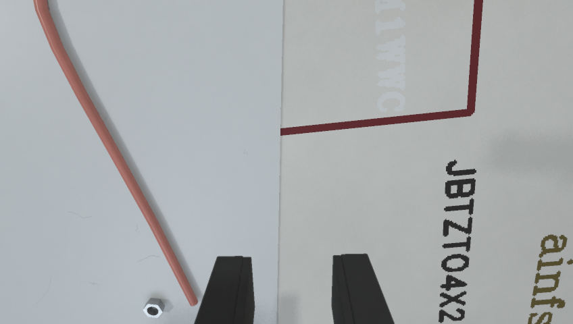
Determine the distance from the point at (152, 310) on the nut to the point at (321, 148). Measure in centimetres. roughly 13.7 cm
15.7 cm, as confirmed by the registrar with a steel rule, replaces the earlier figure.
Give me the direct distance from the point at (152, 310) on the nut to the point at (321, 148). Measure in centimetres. Using the given value, 15.7 cm.
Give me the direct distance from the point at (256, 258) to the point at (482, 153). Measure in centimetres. It comes to 14.5 cm.
